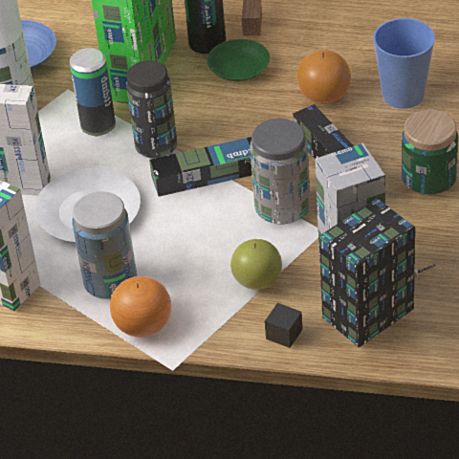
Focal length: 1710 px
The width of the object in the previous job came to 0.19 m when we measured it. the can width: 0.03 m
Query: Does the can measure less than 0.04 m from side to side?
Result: Yes.
